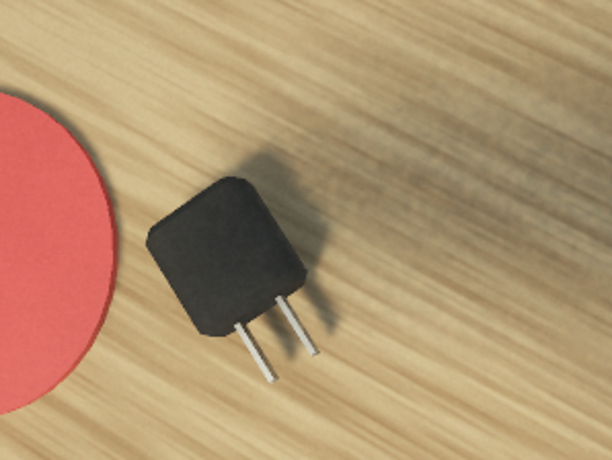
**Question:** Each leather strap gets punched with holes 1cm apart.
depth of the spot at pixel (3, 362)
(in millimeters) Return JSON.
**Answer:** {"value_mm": 242}

